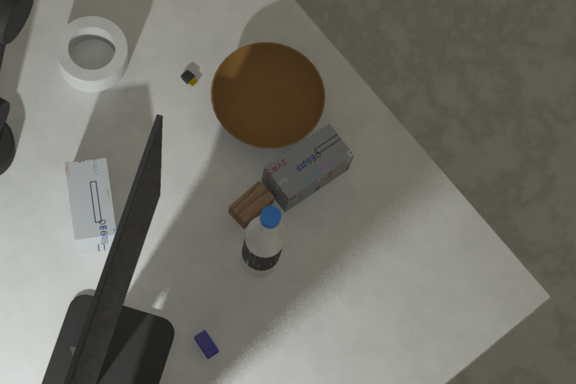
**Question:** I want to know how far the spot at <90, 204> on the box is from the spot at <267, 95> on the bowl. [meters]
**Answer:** roughly 0.36 meters

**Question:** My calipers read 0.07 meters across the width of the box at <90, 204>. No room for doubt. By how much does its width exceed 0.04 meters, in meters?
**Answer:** That comes to 0.03 meters.

